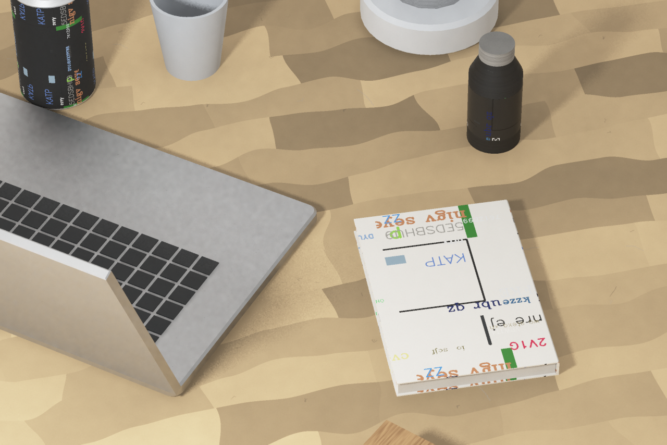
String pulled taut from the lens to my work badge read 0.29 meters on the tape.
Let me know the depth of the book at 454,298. 2.33 meters
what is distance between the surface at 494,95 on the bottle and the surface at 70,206 0.36 meters
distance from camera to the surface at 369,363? 2.3 meters
